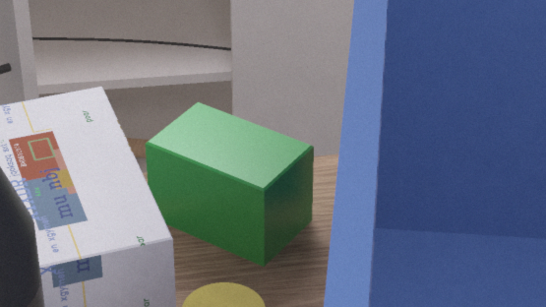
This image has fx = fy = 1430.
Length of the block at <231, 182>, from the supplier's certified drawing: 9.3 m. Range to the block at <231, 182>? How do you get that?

9.3 m can't be right, so I'll go by the picture.
True size ≈ 9.3 cm
Endpoints: (145, 152), (311, 214)
Size in the image = √((311 - 145)² + (214 - 152)²) = 177 px
Distance from the camera = focal length · true size / size in the image = 1430 · 9.3 / 177 = 75.1 cm
